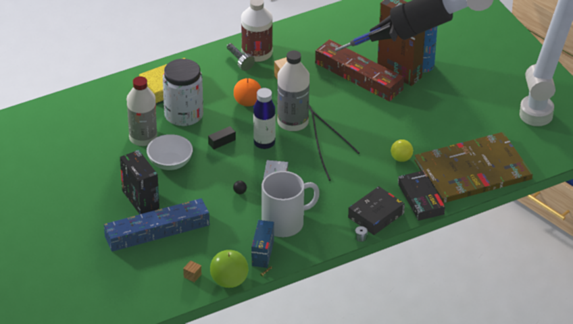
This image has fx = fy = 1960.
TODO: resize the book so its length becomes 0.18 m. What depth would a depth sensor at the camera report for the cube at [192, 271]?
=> approximately 3.82 m
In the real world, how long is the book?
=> approximately 0.2 m
